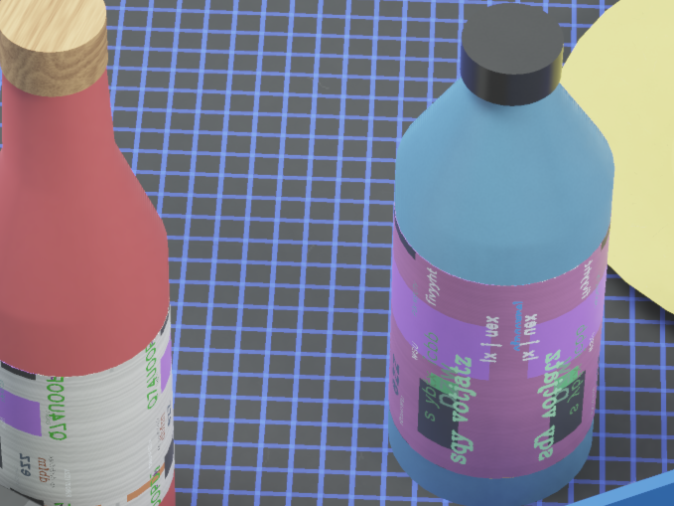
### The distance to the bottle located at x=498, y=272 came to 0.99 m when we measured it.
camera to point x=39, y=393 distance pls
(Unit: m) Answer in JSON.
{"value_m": 0.97}

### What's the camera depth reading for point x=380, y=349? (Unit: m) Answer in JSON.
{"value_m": 1.09}

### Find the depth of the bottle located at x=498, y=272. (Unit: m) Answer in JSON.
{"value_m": 0.99}

